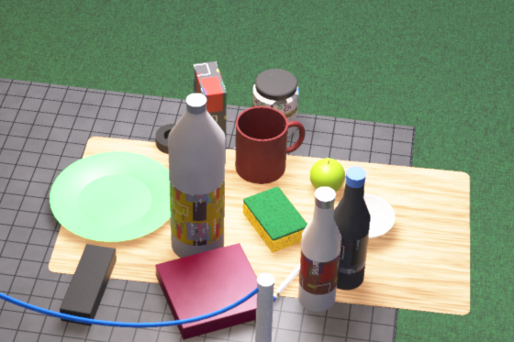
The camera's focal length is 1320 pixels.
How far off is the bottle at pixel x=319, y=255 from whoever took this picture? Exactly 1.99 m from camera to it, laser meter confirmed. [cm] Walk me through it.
Distance from the camera ≈ 199.0 cm (given)
No estimate is needed, so the answer is 199.0 cm.
